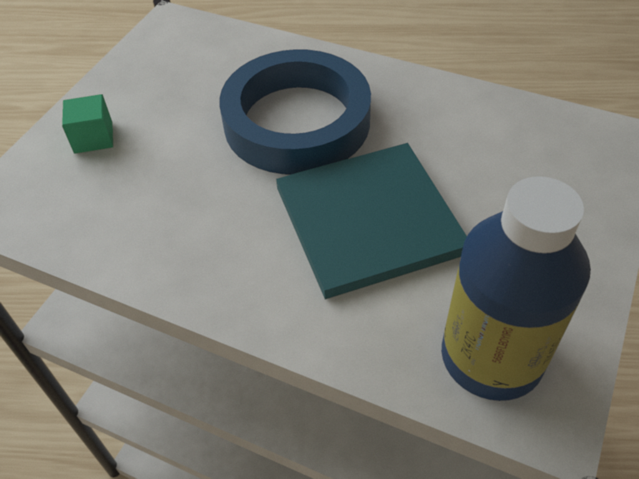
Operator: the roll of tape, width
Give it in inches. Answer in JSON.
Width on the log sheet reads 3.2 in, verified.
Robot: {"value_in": 3.2}
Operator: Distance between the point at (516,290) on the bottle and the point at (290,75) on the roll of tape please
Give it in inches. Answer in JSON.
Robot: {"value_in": 8.7}
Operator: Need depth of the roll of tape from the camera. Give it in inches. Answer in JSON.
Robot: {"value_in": 15.6}
